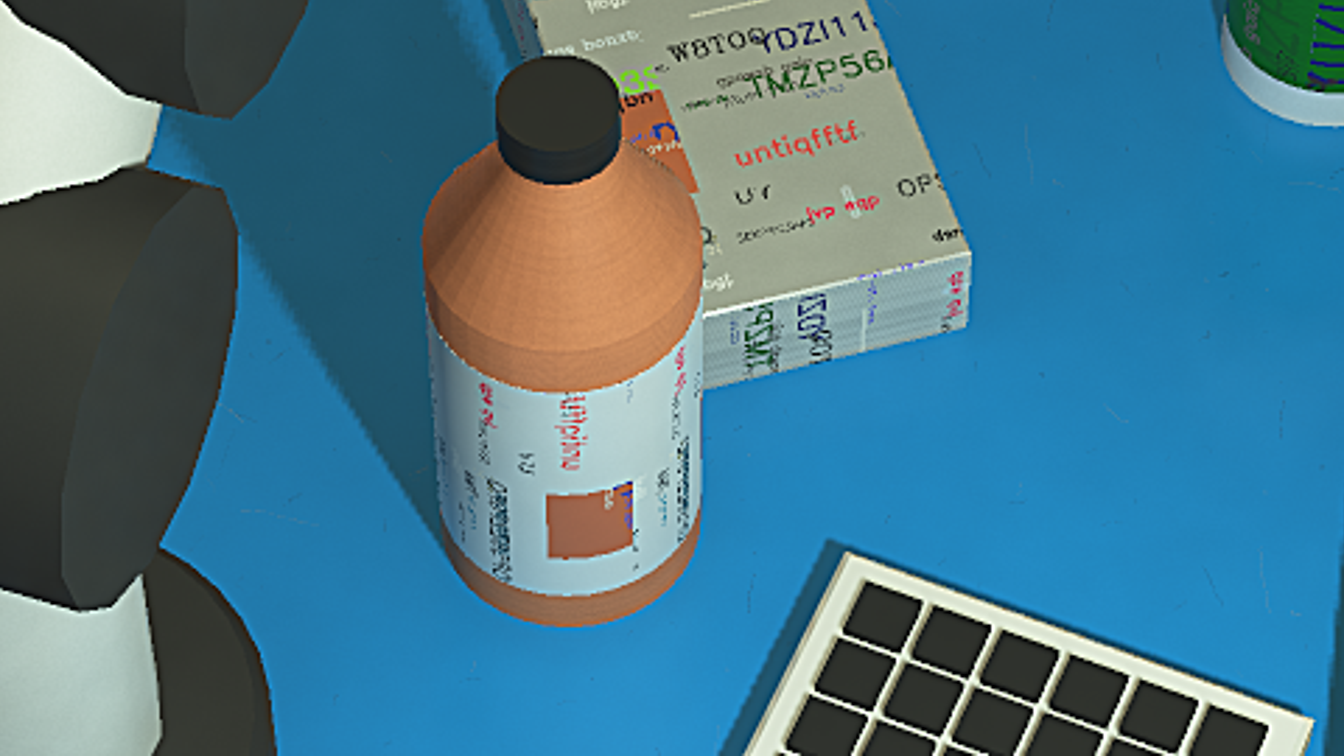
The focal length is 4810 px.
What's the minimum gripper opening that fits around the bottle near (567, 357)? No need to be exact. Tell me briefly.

The true width of the bottle near (567, 357) is 7 centimeters.

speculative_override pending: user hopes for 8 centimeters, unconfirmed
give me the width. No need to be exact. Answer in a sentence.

The width across the bottle near (567, 357) works out to 7 centimeters.

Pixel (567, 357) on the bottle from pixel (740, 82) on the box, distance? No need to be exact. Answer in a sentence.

Measured in 3D, the distance from pixel (567, 357) on the bottle to pixel (740, 82) on the box is 18 centimeters.

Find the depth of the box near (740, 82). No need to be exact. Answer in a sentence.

The distance from the camera to the box near (740, 82) is 133 centimeters.

